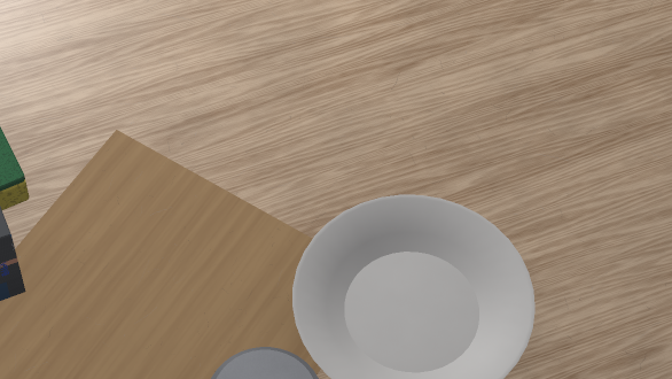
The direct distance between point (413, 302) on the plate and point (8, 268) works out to 11.3 in.
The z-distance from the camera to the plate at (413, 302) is 47.4 in.
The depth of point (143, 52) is 51.9 in.
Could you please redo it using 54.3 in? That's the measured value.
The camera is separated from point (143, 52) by 54.3 in.
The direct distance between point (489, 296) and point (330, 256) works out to 4.8 in.
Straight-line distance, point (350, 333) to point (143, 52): 12.2 in.
